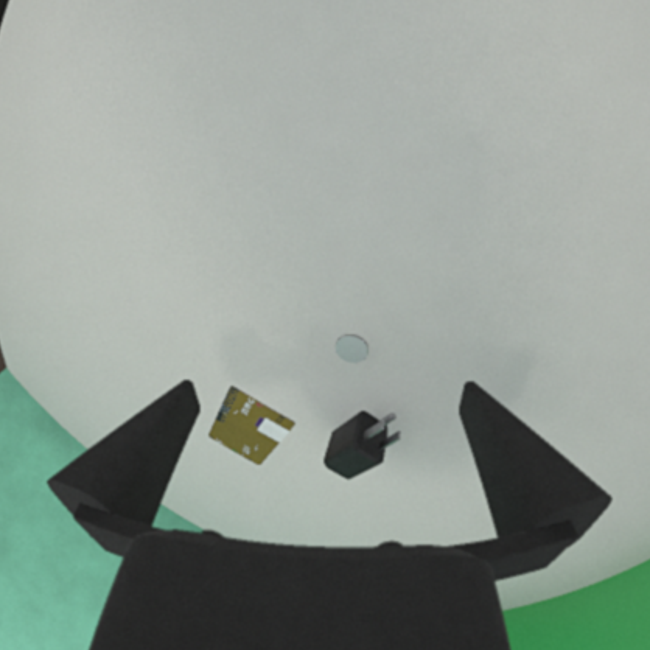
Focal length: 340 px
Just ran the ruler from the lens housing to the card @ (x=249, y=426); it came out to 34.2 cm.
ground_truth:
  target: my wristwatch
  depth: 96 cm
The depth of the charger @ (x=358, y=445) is 25.1 cm.
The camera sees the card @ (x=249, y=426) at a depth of 34.2 cm.
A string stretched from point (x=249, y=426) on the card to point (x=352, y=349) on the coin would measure 16.5 cm.
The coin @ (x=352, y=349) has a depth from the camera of 24.9 cm.
